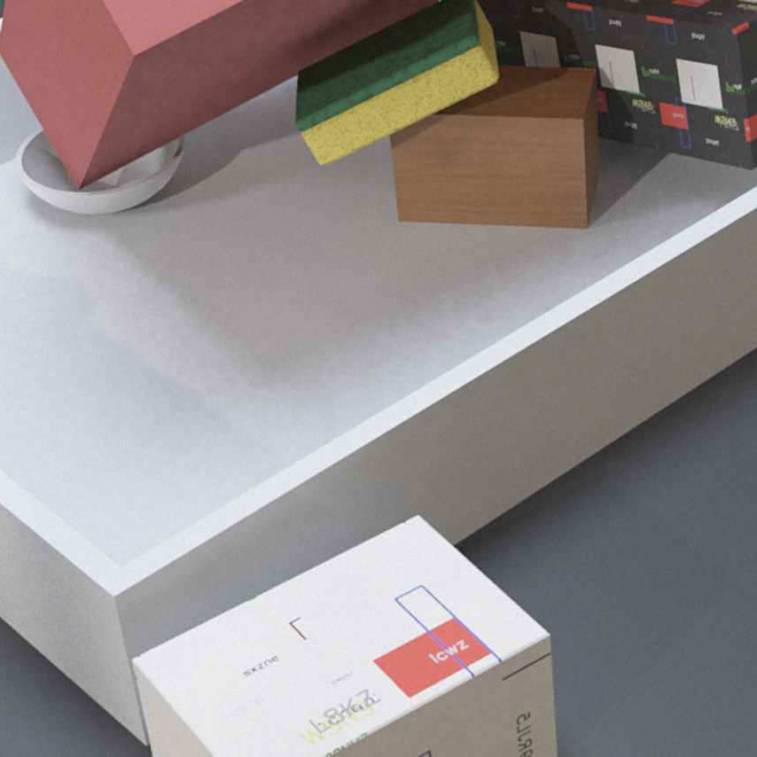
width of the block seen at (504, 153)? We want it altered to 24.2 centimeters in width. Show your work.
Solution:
Depth: about 105.4 cm
Edges: (390, 143), (597, 148)
Apparent size = sqrt((597 - 390)^2 + (148 - 143)^2) = 207 px
Focal length: about 2200 px
Actual size = depth * apparent size / focal length = 105.4 * 207 / 2200 = 9.9 cm
